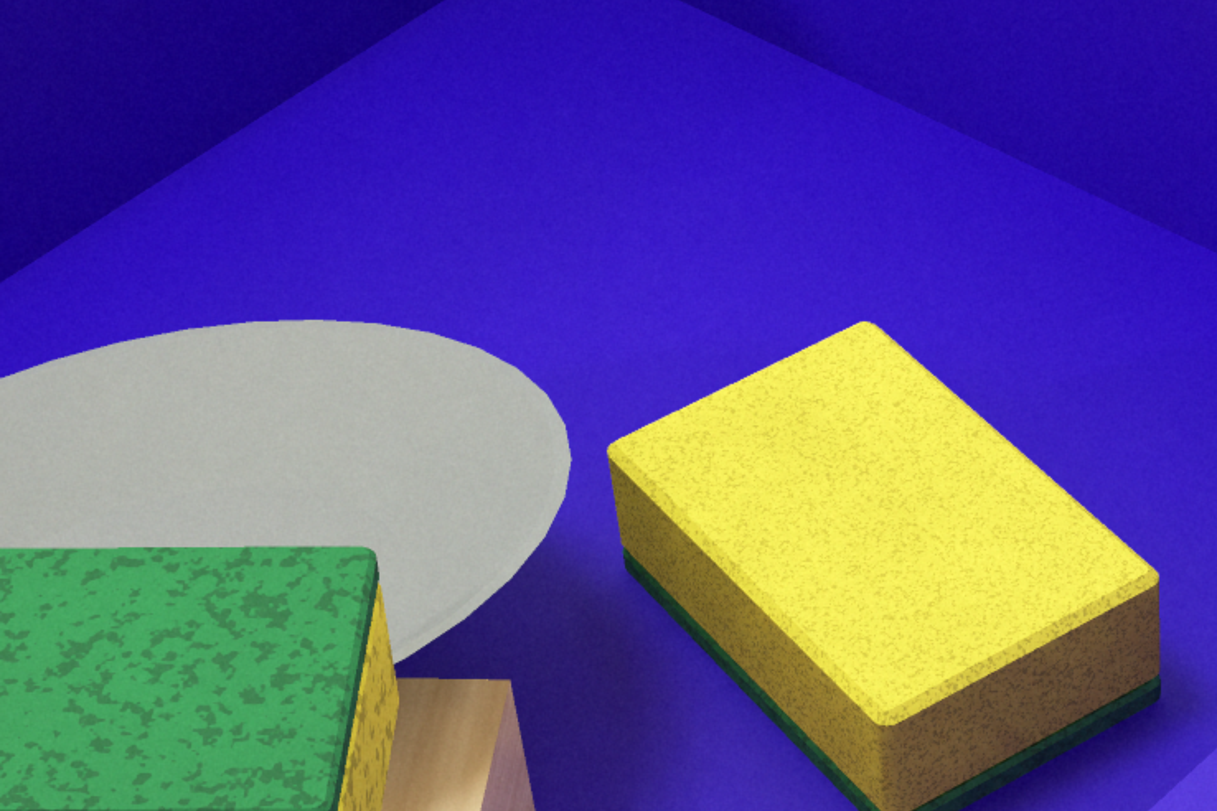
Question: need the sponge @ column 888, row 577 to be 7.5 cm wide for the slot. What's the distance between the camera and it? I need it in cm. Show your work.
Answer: True size ≈ 7.1 cm
Edges: (752, 698), (1013, 446)
Apparent size = √((1013 - 752)² + (698 - 446)²) = 363 px
Focal length ≈ 3580 px
Distance = focal length × true size / apparent size = 3580 × 7.1 / 363 = 70.0 cm
